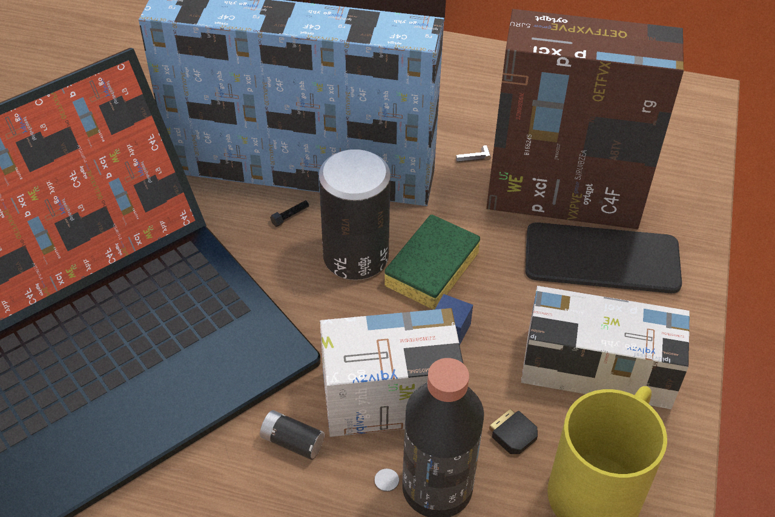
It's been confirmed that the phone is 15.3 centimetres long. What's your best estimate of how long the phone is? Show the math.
True span = 15.3 cm (given)
There's nothing to calculate: the length is 15.3 cm.
